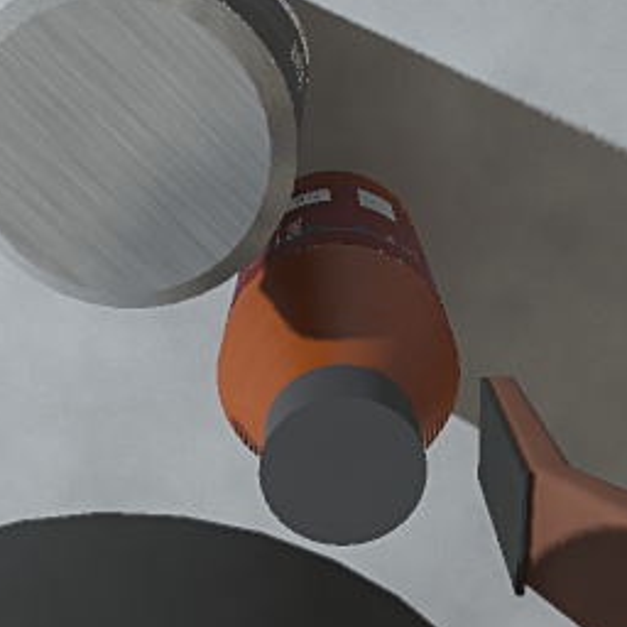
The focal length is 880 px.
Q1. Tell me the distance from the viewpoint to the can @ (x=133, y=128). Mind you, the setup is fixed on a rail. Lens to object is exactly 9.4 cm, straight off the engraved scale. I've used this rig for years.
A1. 9.4 cm

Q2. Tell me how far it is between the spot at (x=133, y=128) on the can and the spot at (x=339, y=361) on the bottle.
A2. approx. 4.7 cm

